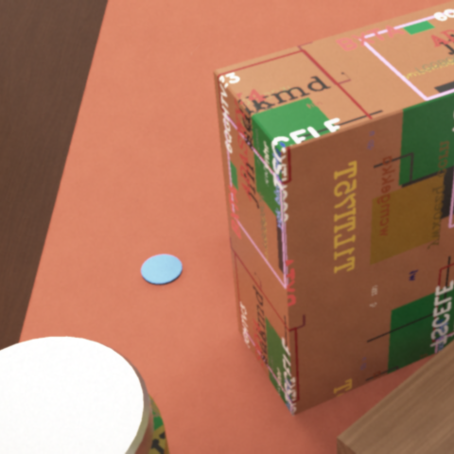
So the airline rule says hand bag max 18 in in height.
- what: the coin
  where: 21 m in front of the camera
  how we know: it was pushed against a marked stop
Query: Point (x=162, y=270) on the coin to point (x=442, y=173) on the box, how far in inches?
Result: 7.6 in
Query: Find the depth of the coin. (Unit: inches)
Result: 21 m can't be right. It looks like about 20.9 in.
